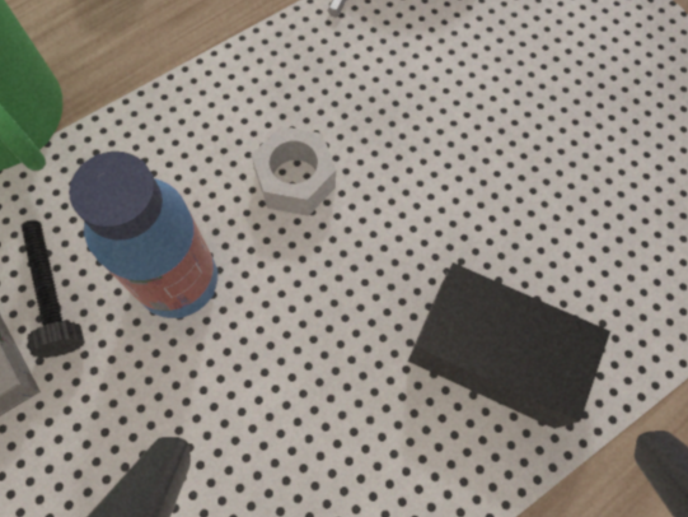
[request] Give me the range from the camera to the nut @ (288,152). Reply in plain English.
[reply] The camera sees the nut @ (288,152) at a depth of 13.3 inches.
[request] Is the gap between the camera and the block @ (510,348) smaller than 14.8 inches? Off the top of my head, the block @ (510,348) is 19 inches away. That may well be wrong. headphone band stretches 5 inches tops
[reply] Yes.
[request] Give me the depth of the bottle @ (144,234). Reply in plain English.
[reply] The z-distance from the camera to the bottle @ (144,234) is 9.4 inches.
